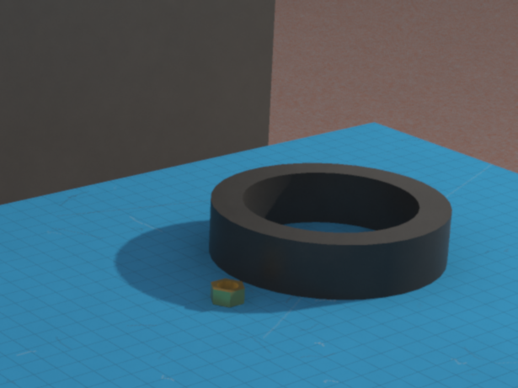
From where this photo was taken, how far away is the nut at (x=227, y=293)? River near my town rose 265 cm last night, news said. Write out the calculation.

Actual span: about 1.3 cm
Edges: (210, 293), (244, 293)
Span in pixels = 244 - 210 = 34 px
Focal length: about 1650 px
Depth = focal length * actual span / span in pixels = 1650 * 1.3 / 34 = 63.1 cm
